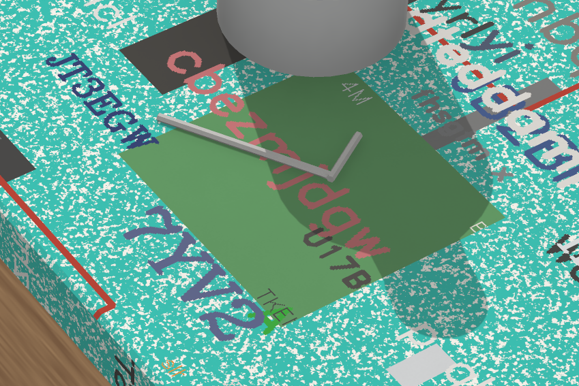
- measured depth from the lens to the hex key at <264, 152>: 1.17 m
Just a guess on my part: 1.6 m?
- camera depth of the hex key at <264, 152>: 1.17 m
